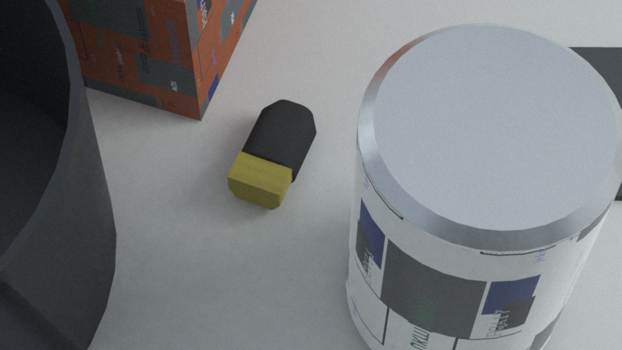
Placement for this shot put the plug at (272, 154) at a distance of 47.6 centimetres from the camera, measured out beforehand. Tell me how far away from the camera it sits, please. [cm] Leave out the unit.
47.6

